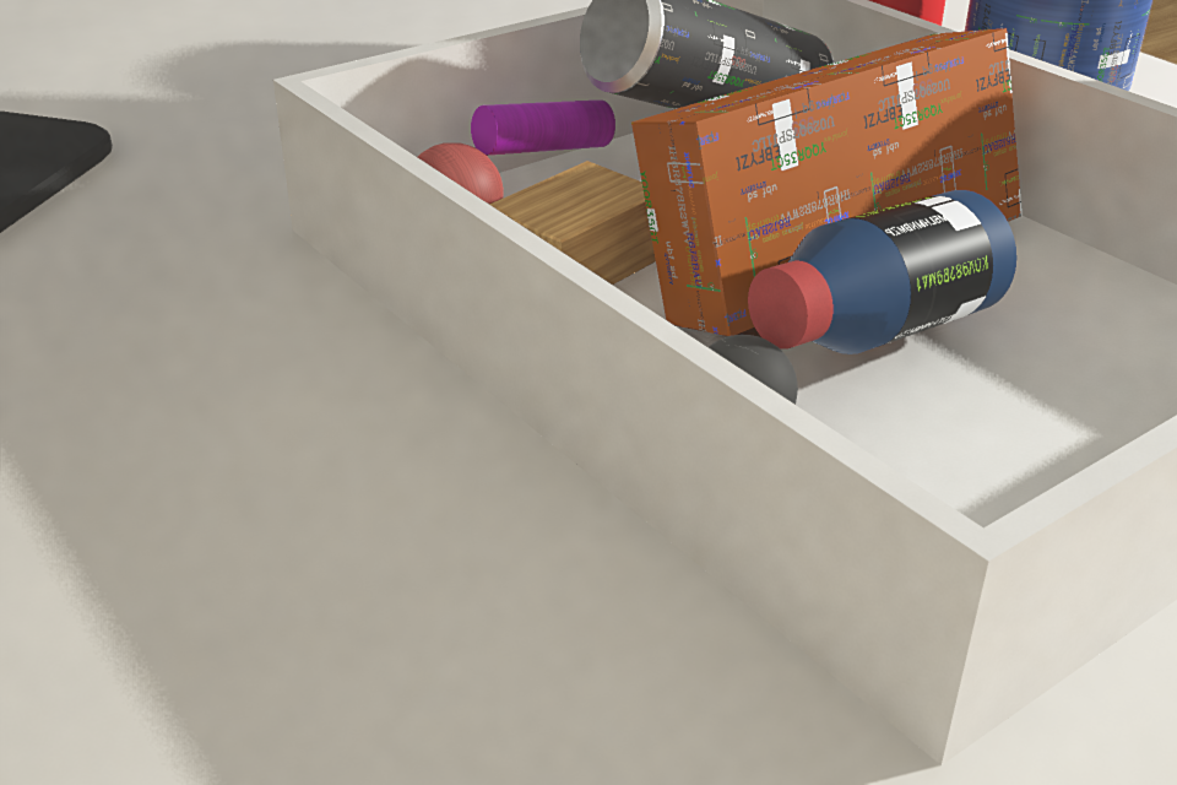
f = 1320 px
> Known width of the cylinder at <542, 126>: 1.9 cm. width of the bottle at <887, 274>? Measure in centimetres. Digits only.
4.2
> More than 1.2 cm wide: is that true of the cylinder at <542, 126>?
yes
